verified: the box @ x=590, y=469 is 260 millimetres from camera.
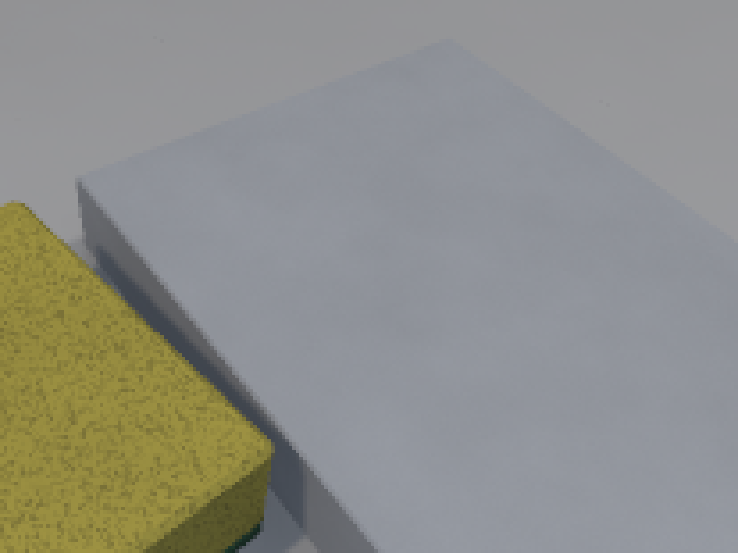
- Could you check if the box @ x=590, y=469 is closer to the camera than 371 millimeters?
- yes
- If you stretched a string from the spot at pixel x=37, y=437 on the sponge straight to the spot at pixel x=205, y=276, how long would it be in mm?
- 89 millimeters
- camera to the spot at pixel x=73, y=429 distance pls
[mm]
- 223 millimeters
